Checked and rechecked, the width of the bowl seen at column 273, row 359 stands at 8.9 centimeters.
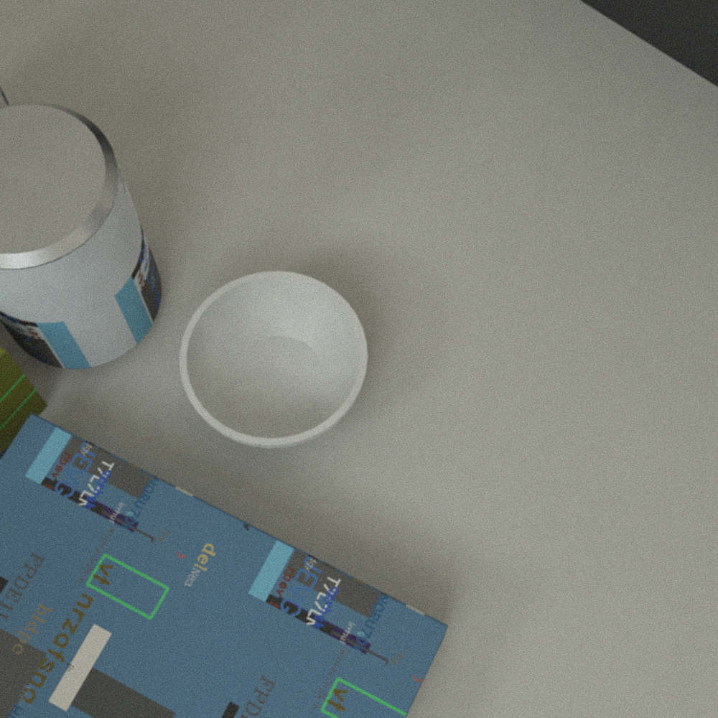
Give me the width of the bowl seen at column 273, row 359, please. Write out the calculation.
Actual size = 8.9 cm (given)
Answer: 8.9 cm
